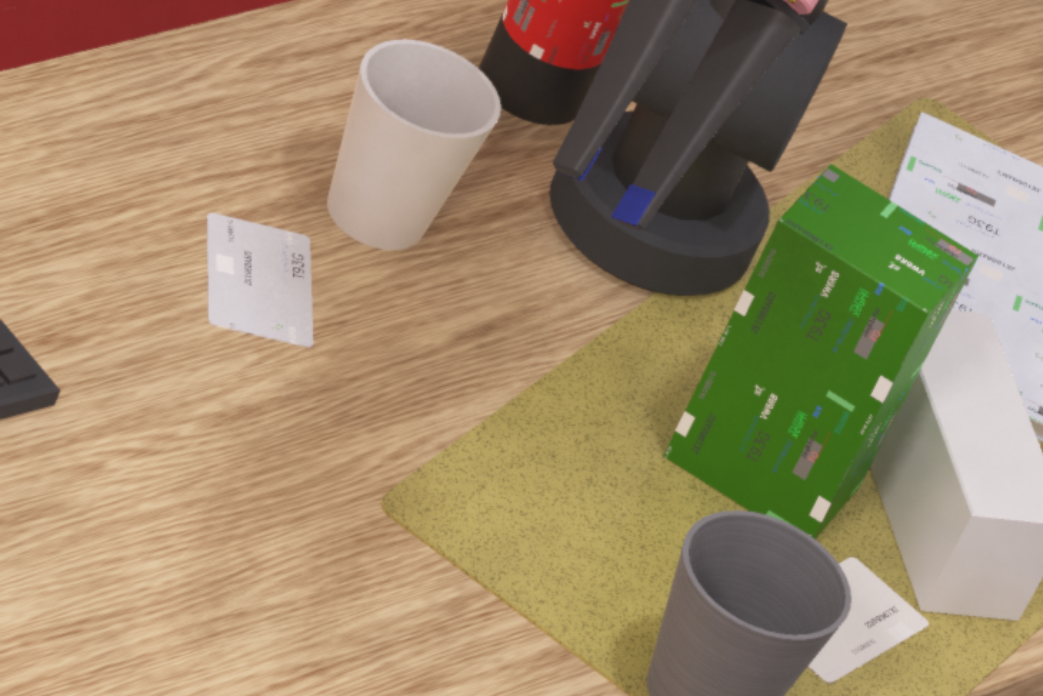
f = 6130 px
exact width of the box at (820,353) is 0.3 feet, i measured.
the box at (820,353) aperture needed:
0.3 feet.
